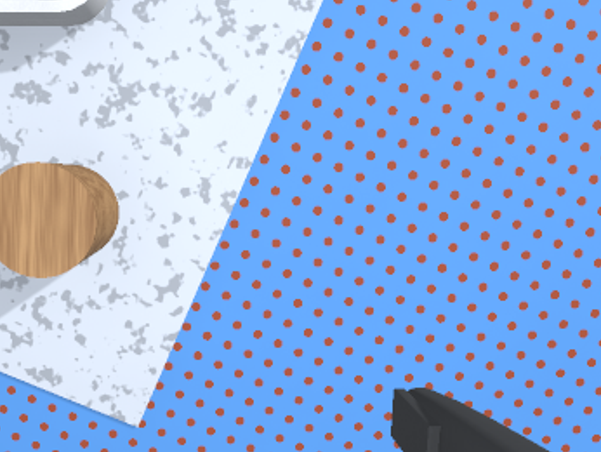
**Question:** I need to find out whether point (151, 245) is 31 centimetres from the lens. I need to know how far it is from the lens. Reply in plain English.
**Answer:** The camera sees point (151, 245) at a depth of 23 centimetres.

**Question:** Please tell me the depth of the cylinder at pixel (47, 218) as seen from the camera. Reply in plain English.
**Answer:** The scene depth at the cylinder at pixel (47, 218) is 18 centimetres.

